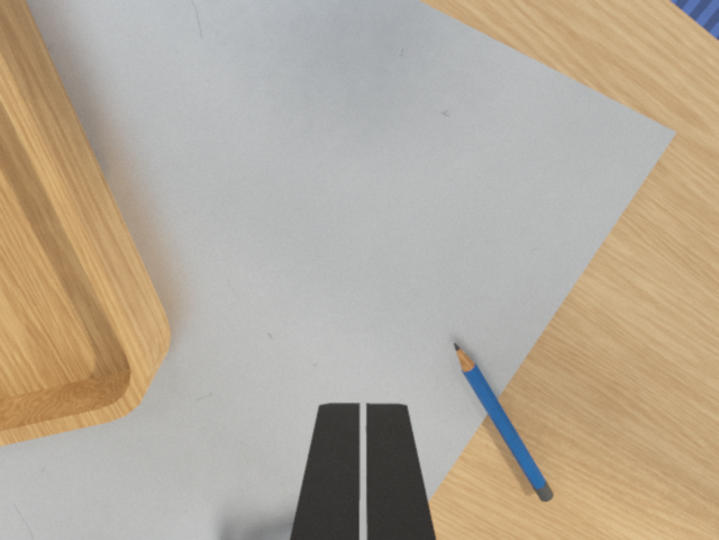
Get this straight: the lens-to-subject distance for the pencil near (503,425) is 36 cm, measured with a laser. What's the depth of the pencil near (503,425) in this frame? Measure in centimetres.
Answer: 36
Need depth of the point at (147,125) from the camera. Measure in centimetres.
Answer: 30
